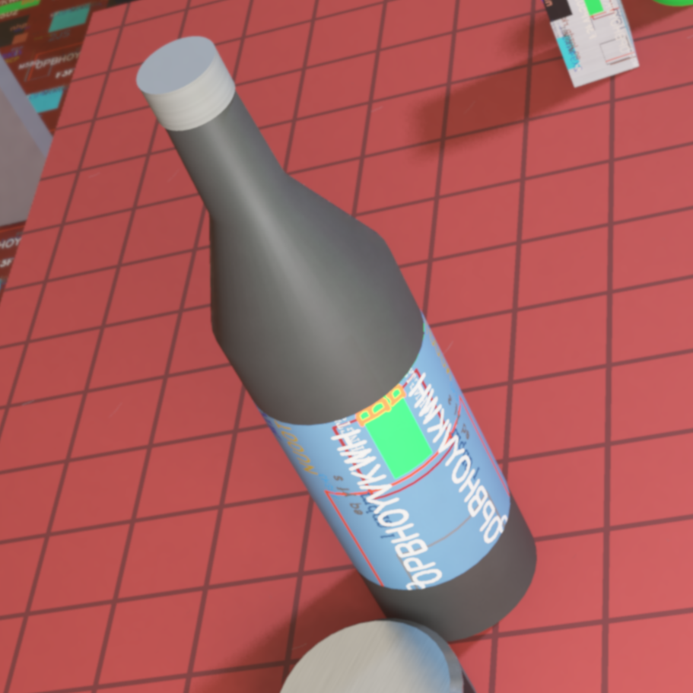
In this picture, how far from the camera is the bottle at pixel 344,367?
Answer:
709 mm.
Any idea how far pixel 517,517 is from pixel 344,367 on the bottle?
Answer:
151 mm.
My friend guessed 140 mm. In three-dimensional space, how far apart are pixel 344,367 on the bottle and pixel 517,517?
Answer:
151 mm.
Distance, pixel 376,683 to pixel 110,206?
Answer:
454 mm.
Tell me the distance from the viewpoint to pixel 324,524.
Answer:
901 mm.
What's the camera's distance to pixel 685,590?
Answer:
798 mm.
